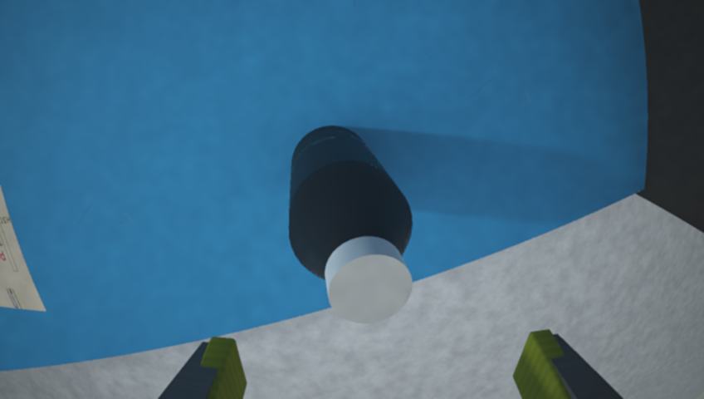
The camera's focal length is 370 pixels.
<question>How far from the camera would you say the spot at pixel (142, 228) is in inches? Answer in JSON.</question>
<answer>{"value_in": 10.3}</answer>
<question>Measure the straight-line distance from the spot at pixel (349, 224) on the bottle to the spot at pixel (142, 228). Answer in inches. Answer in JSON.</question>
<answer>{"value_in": 8.2}</answer>
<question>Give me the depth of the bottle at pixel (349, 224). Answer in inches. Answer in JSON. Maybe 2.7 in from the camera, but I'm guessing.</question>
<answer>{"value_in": 5.5}</answer>
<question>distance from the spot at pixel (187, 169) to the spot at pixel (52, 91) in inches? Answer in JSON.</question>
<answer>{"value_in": 5.3}</answer>
